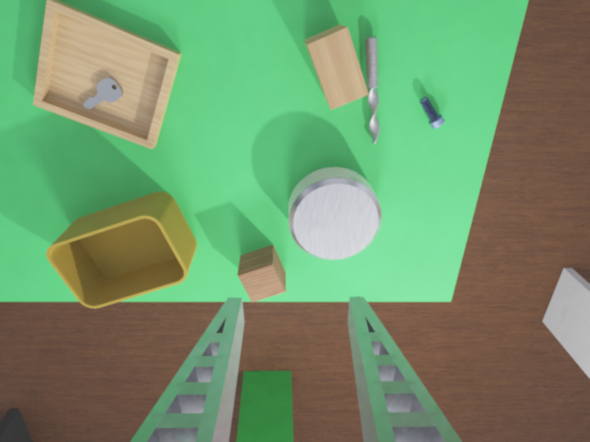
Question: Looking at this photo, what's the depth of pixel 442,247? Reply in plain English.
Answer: 42.5 centimeters or so.

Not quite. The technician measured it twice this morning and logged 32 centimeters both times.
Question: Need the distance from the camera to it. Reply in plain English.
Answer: The camera is 32 centimeters from pixel 442,247.

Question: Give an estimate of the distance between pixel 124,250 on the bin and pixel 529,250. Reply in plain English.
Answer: Straight line: 115.6 centimeters.

